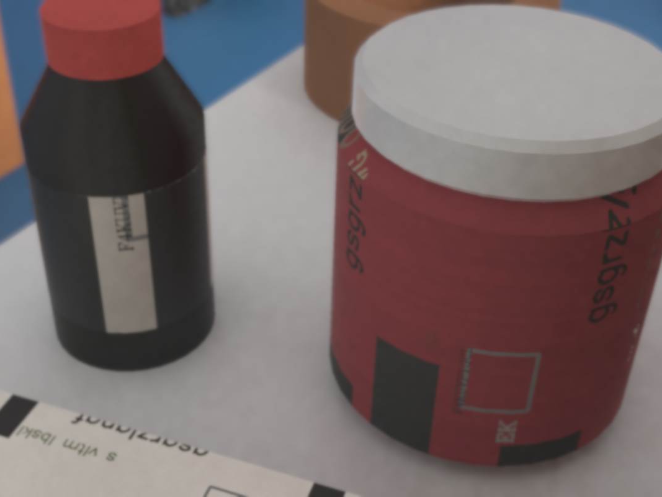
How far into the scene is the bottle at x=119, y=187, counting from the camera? 24.7 centimeters
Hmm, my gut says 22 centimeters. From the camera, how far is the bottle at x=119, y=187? 24.7 centimeters
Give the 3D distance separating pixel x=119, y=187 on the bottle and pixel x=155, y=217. 1.4 centimeters
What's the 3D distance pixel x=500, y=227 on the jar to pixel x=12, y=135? 144 centimeters
